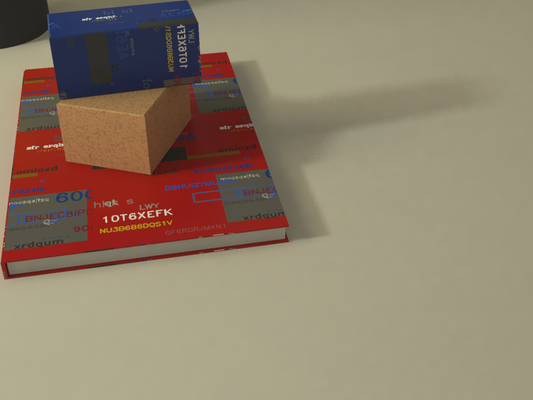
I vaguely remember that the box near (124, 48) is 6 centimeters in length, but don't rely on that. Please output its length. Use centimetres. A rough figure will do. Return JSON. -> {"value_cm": 8}
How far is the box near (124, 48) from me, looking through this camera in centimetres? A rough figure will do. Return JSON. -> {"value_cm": 43}
